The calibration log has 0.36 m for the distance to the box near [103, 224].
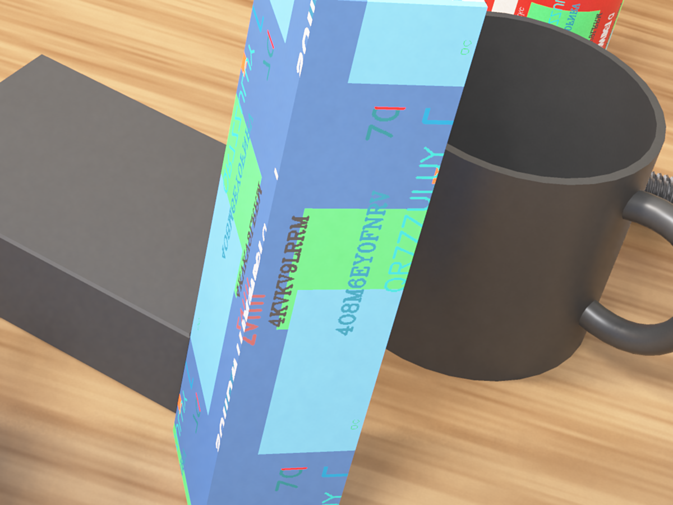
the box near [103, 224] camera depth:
0.36 m
